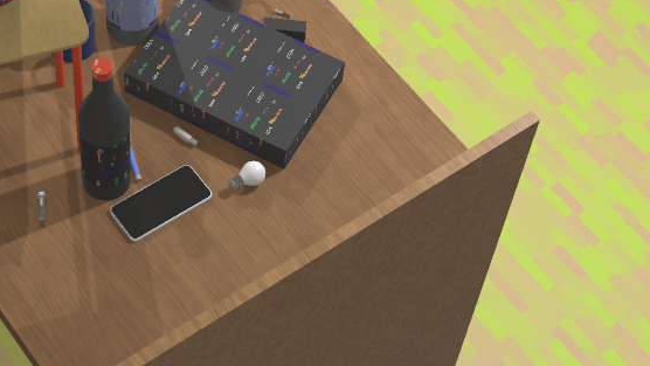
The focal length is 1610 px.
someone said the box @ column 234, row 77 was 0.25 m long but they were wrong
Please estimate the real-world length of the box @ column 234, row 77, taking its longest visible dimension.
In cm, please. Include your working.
Depth ≈ 261.6 cm
Edges: (152, 36), (317, 117)
Span in pixels = √((317 − 152)² + (117 − 36)²) = 184 px
Real span = depth × span in pixels ÷ focal length = 261.6 × 184 ÷ 1610 = 29.9 cm
